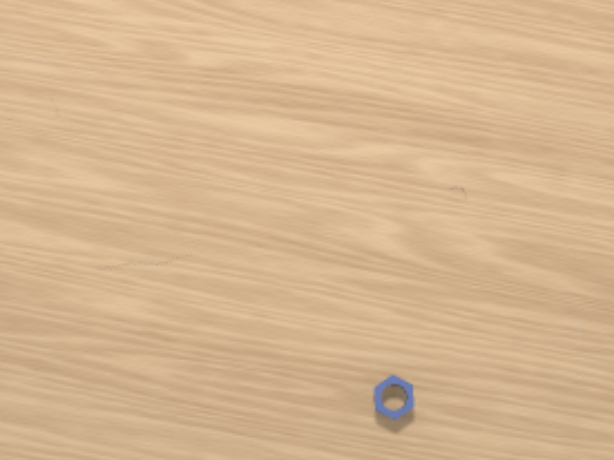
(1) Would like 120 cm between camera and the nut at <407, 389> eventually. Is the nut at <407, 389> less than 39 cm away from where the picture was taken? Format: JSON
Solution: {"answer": true}
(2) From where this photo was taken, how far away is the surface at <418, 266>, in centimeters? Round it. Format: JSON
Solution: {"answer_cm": 35}
